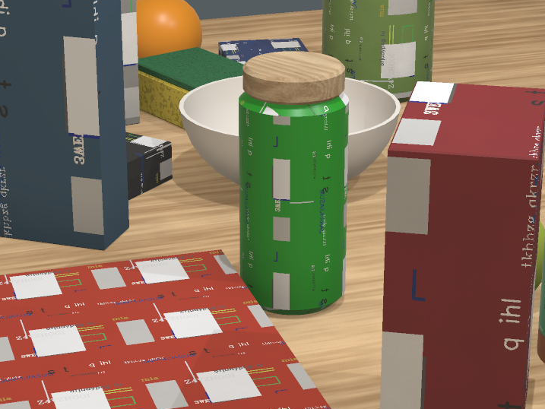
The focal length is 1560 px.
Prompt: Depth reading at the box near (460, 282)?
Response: Around 67.2 cm.

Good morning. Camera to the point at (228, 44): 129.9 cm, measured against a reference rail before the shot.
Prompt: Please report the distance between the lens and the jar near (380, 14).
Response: Depth: 120.6 cm.

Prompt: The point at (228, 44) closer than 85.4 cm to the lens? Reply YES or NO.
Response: NO.

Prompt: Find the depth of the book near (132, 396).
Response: The camera is 74.7 cm from the book near (132, 396).

